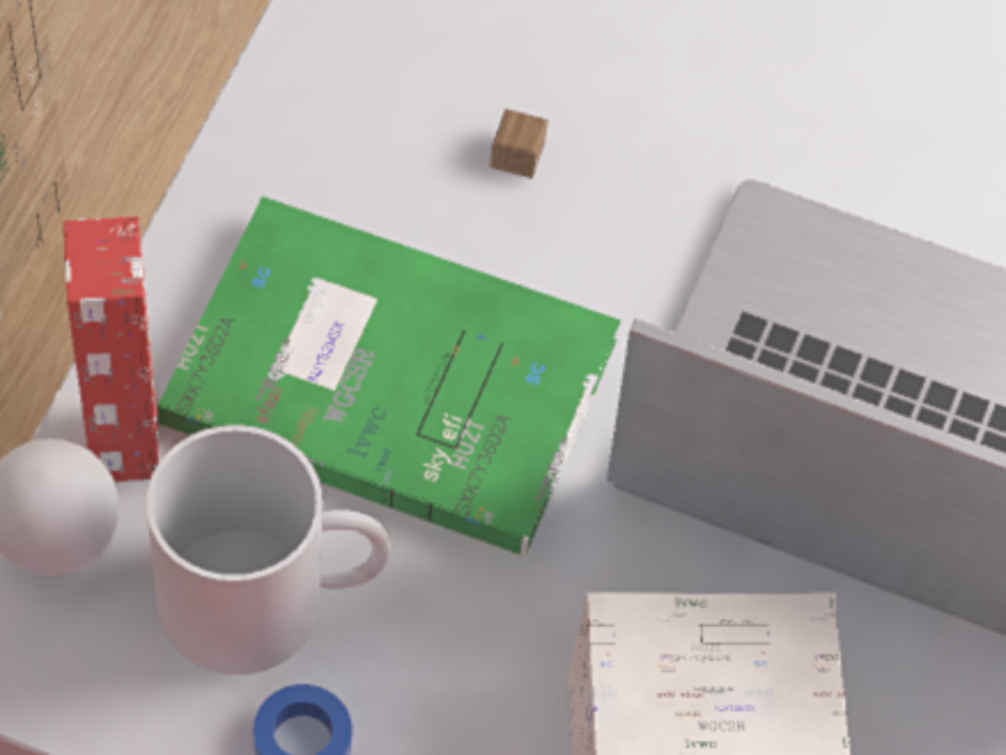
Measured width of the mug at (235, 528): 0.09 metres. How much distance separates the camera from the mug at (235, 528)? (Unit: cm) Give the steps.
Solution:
Actual size: about 9.0 cm (as stated)
Opposite edges: (158, 466), (314, 622)
Size in pixels = sqrt((314 - 158)^2 + (622 - 466)^2) = 221 px
Focal length: about 2660 px
Depth = focal length * actual size / size in pixels = 2660 * 9.0 / 221 = 108.3 cm
